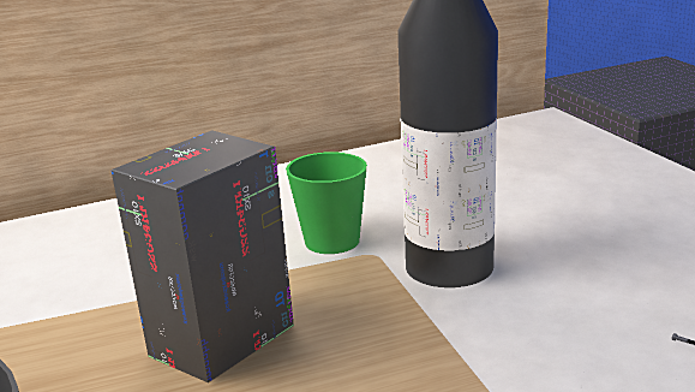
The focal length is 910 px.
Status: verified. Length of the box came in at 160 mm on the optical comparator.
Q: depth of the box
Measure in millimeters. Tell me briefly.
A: 602 mm from the camera.
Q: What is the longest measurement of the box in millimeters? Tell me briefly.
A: 160 mm end to end.
